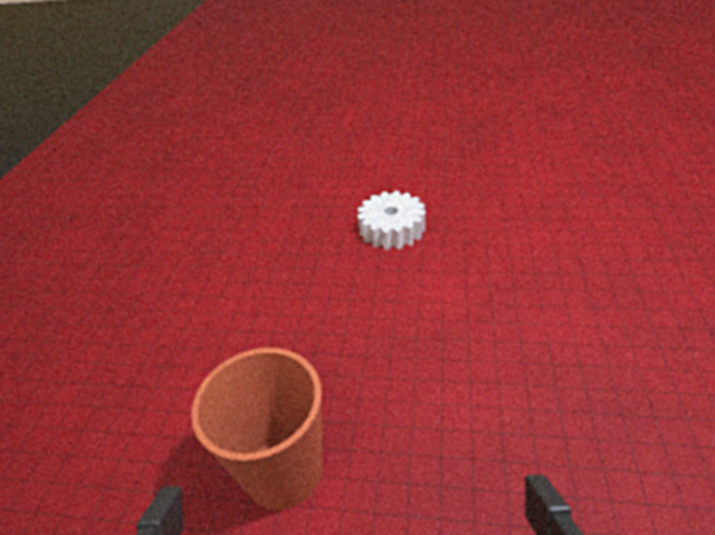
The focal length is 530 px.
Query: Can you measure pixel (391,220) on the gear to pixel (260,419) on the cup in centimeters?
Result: approx. 21 centimeters
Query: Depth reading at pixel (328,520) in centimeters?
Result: approx. 29 centimeters
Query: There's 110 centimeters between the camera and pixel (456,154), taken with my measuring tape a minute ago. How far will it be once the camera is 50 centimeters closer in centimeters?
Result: 60 centimeters
